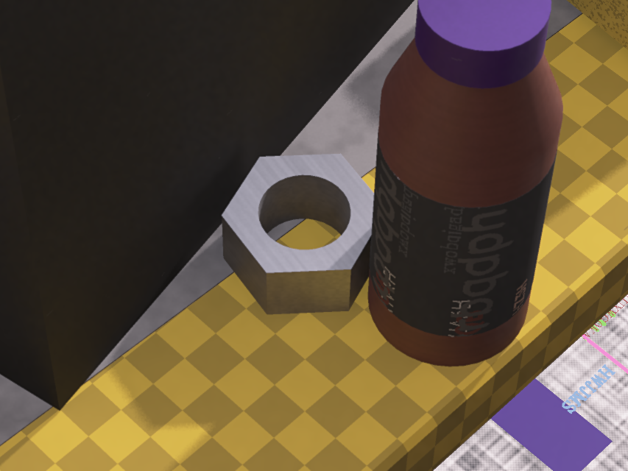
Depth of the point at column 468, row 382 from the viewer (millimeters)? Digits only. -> 538
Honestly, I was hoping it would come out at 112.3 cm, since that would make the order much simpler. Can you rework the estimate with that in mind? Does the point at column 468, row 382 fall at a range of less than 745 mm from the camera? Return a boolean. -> True
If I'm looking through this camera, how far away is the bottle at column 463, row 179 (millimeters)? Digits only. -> 474
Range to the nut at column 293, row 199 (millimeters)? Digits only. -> 560
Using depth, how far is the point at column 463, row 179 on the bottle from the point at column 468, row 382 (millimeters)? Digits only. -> 83
